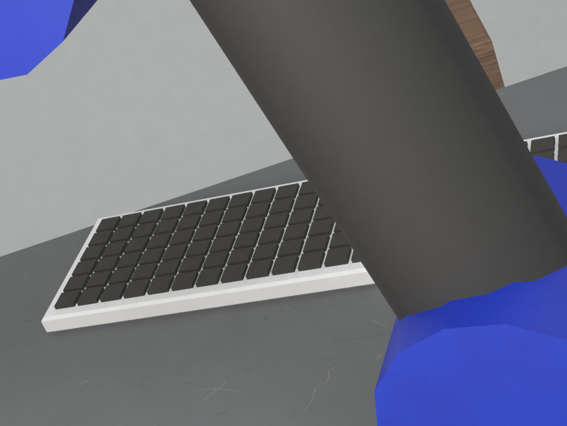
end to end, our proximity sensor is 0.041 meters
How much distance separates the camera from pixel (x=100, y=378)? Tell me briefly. Pixel (x=100, y=378) sits about 0.846 meters away.
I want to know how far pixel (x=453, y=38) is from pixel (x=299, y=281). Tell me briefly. Roughly 0.477 meters in a straight line.
